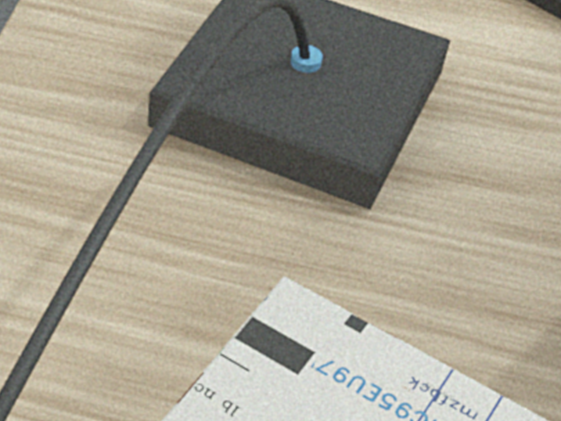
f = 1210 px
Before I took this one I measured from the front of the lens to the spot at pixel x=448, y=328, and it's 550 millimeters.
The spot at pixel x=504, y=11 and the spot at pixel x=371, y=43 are 117 millimeters apart.
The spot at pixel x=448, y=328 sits 550 millimeters from the camera.
